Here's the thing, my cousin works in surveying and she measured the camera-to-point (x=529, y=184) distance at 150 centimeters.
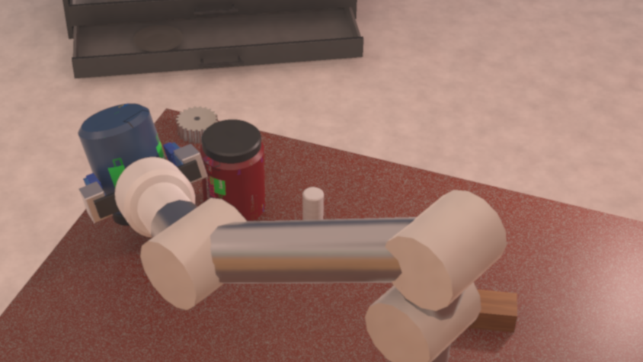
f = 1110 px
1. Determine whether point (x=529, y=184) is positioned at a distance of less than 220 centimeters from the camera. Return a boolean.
true
